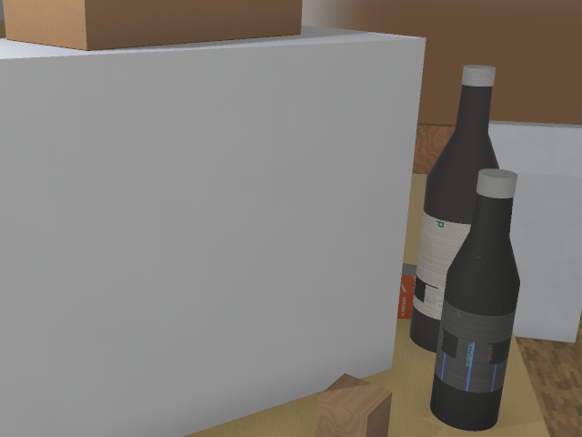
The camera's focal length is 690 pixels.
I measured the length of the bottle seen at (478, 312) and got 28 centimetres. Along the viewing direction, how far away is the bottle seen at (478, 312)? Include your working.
Actual span ≈ 28.0 cm (from the question)
Edges: (463, 429), (497, 169)
Apparent span = √((497 − 463)² + (429 − 169)²) = 262 px
Distance = focal length × actual span ÷ apparent span = 690 × 28.0 ÷ 262 = 73.7 cm
